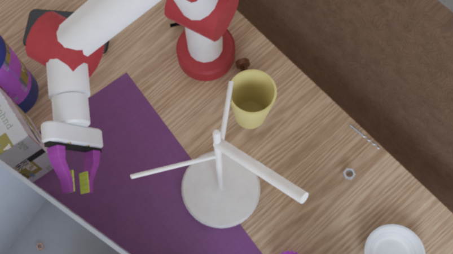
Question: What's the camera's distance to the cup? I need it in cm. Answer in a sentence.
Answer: I'd estimate 91.1 cm.

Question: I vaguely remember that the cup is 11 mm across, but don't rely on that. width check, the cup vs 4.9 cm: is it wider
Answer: Yes

